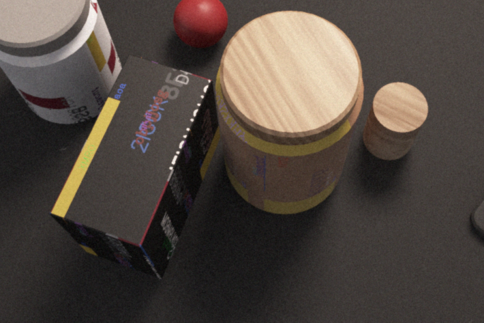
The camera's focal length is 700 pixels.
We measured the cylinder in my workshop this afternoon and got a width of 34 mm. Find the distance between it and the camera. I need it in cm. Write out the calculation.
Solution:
Actual size = 3.4 cm (given)
Edges: (370, 109), (417, 132)
Size in the image = √((417 - 370)² + (132 - 109)²) = 52 px
Distance = focal length · actual size / size in the image = 700 · 3.4 / 52 = 45.8 cm
